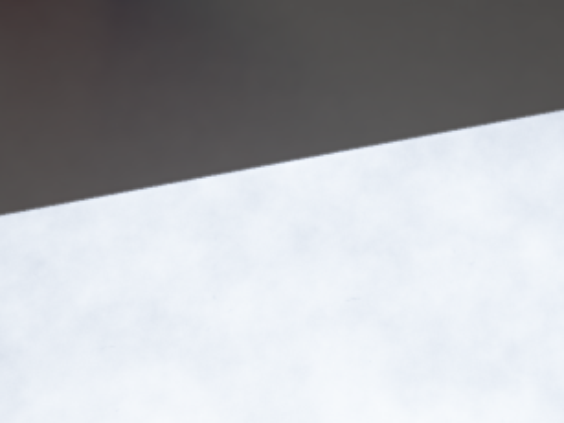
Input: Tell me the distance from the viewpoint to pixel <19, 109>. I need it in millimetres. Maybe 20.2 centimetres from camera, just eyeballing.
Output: Approximately 1541 mm
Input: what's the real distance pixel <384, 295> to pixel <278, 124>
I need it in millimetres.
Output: Approximately 958 mm
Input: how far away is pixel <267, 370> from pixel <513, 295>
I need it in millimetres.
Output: Approximately 162 mm
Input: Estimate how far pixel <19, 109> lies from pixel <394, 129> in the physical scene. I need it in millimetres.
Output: Approximately 696 mm
